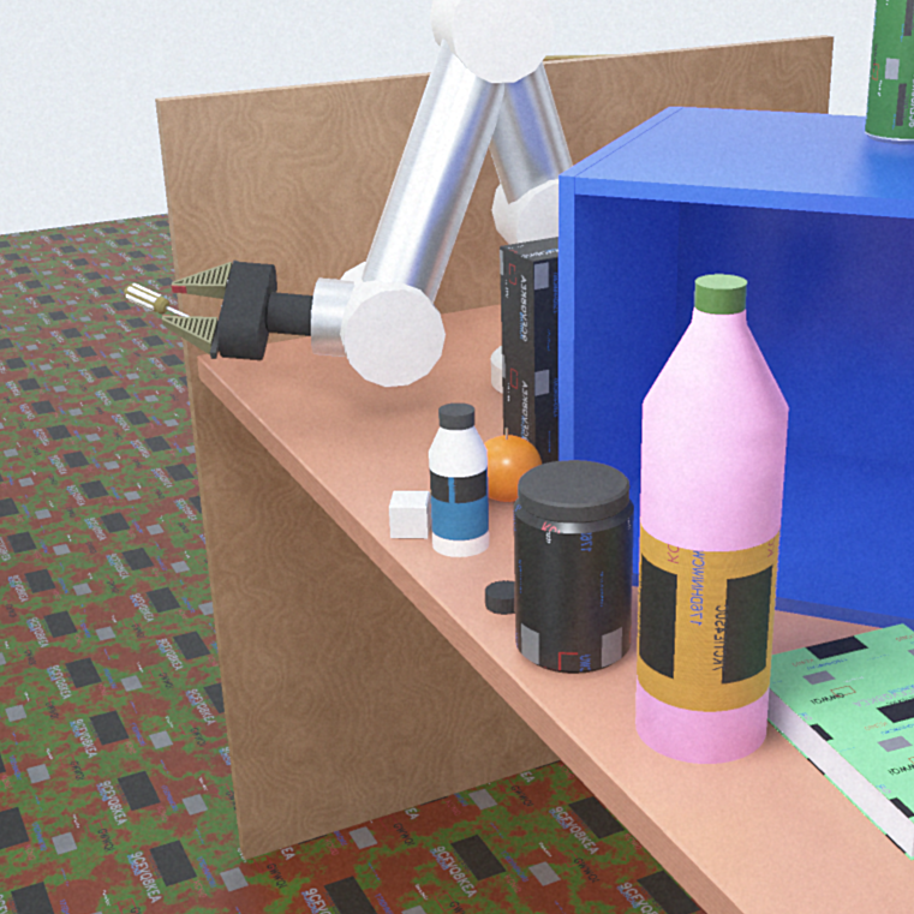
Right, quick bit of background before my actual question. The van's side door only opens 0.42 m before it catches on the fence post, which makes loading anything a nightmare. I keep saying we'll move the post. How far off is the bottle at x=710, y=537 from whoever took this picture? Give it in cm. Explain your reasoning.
True size ≈ 8.5 cm
Endpoints: (640, 517), (779, 521)
Apparent size = sqrt((779 - 640)^2 + (521 - 517)^2) = 139 px
Focal length ≈ 1450 px
Depth = focal length * true size / apparent size = 1450 * 8.5 / 139 = 88.7 cm
